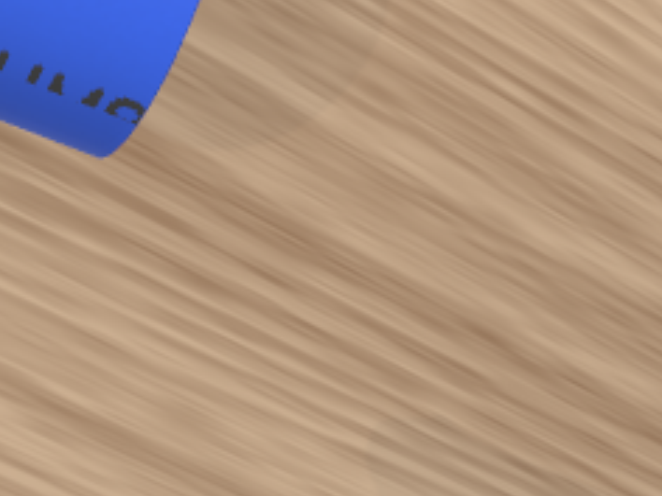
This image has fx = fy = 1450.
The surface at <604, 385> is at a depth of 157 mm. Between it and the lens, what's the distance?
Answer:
157 mm.
